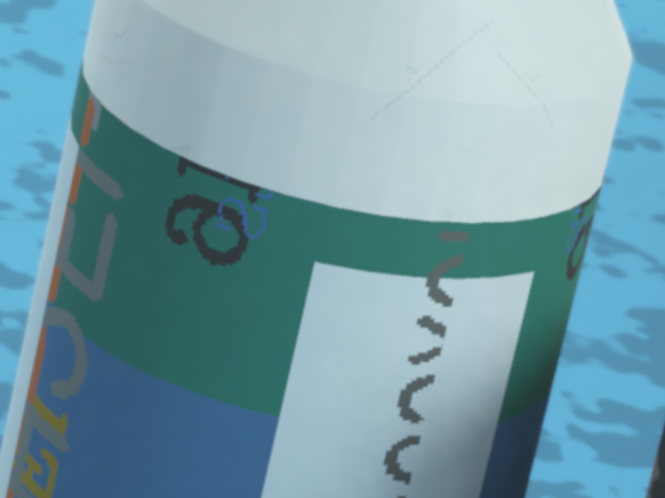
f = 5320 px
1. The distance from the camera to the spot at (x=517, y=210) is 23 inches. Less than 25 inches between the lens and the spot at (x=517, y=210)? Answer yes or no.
yes
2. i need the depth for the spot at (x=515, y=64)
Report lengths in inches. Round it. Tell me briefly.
Relative to the camera, the spot at (x=515, y=64) sits at a depth of 23 inches.
